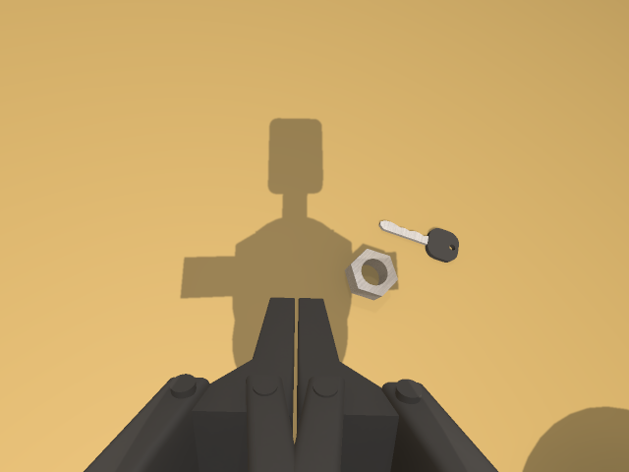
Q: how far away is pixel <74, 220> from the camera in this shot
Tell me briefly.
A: Roughly 207 mm from the viewpoint.
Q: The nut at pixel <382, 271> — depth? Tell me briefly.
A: Estimated at 229 mm.
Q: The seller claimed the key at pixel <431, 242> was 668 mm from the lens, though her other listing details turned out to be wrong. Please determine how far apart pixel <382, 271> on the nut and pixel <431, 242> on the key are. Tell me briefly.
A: Somewhere around 43 mm.
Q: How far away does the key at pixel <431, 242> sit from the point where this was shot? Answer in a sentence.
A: I'd estimate 248 mm.
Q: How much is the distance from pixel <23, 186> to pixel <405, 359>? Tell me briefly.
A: Roughly 247 mm.
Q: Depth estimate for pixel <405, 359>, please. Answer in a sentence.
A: The depth is 221 mm.
